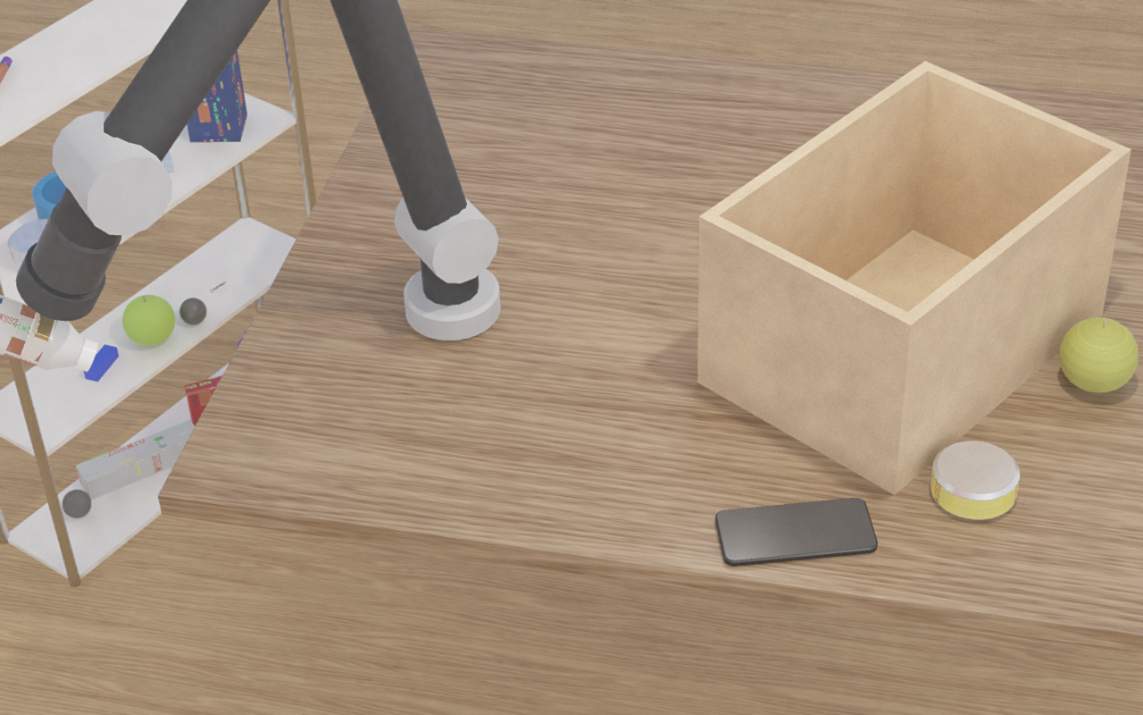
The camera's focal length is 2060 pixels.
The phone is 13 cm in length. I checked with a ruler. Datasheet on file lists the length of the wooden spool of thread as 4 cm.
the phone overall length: 13 cm.
